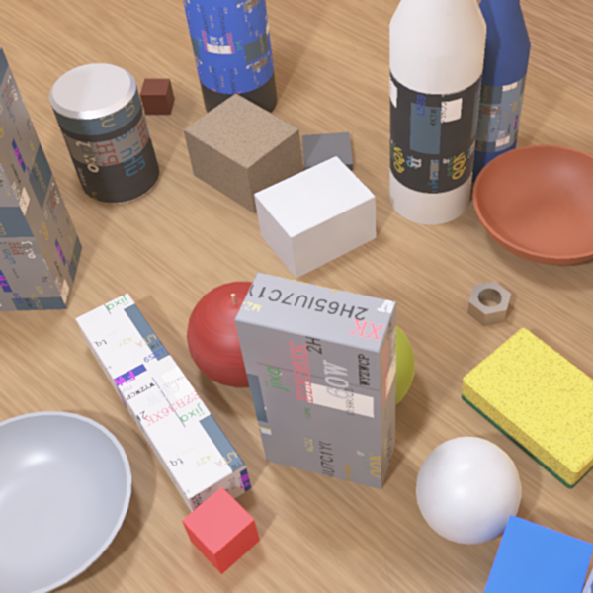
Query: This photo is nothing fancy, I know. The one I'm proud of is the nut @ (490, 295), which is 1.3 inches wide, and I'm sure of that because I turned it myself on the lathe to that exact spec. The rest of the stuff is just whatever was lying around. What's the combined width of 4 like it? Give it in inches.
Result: 5.2 inches
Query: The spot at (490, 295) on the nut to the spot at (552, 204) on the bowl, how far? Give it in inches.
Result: 5.3 inches
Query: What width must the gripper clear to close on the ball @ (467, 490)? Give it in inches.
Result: 2.8 inches
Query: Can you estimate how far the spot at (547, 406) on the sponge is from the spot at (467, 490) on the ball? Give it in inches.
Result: 4.8 inches
